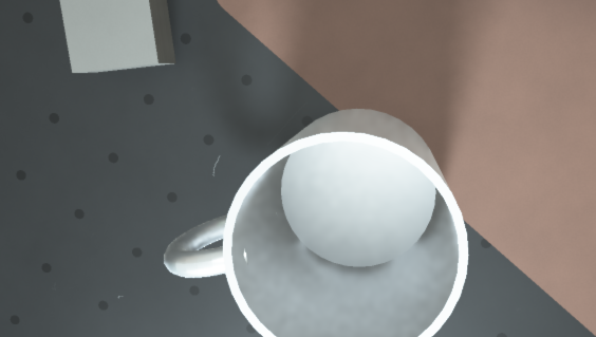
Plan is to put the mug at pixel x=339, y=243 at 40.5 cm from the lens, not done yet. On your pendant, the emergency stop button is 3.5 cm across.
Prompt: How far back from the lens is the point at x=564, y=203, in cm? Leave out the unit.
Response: 29.4

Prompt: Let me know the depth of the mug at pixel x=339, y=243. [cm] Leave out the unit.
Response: 30.9

